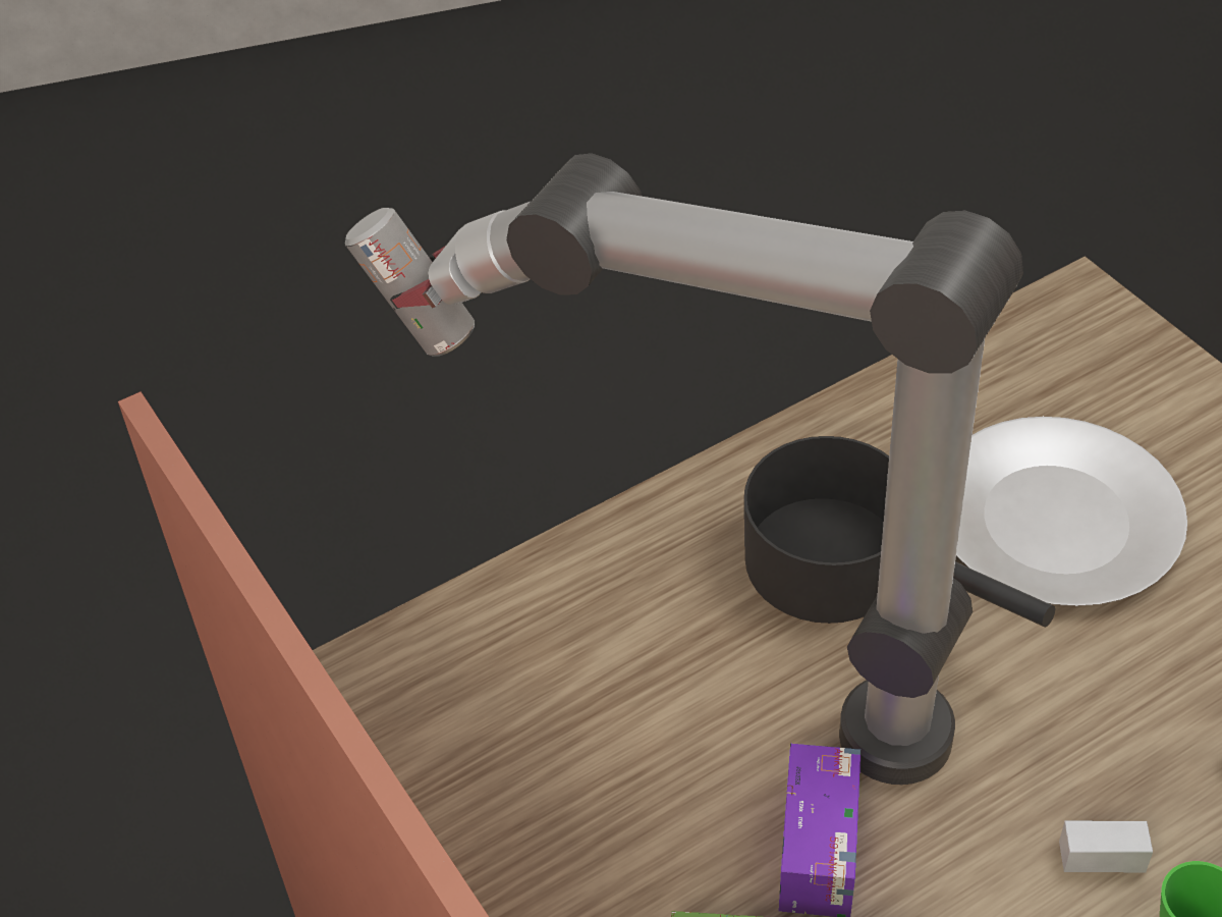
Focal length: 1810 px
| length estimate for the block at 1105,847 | 0.08m |
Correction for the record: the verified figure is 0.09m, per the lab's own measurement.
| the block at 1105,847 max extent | 0.09m |
